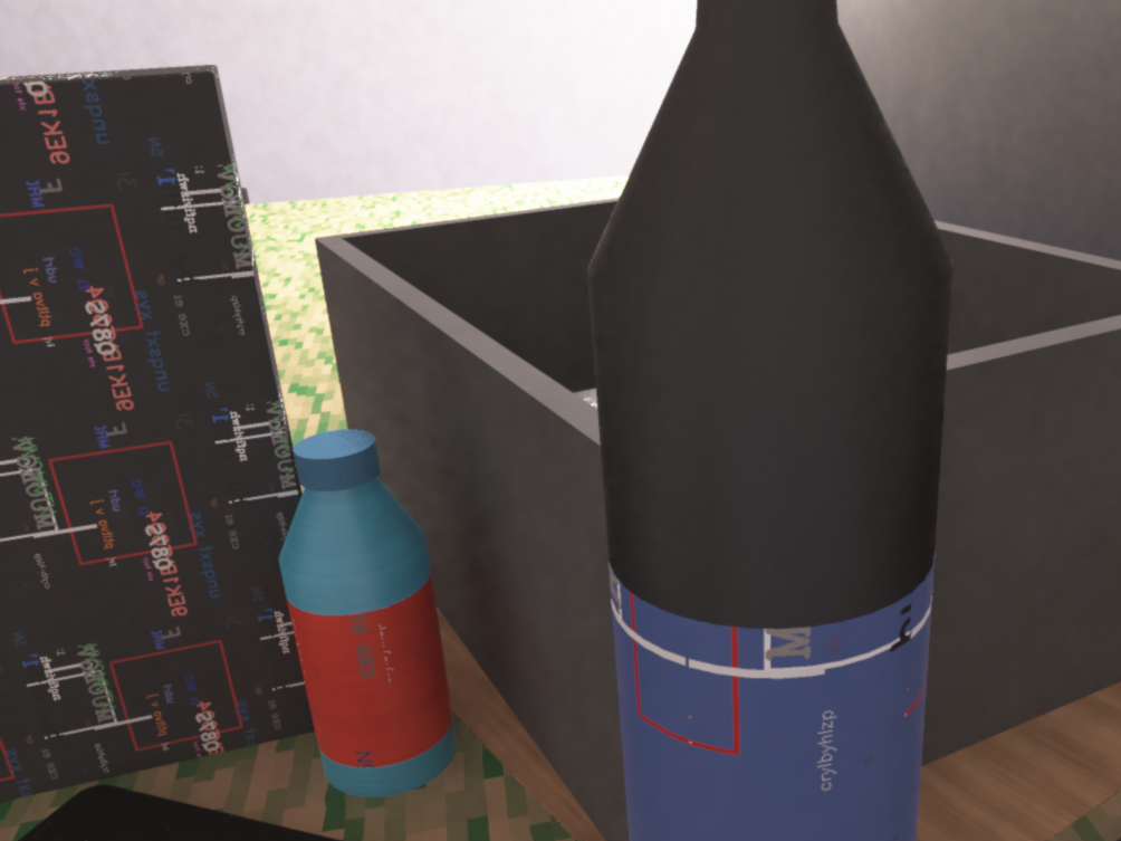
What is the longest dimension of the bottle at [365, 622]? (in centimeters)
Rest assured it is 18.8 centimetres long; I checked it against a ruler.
18.8 centimetres
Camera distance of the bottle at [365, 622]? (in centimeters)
Around 52.6 centimetres
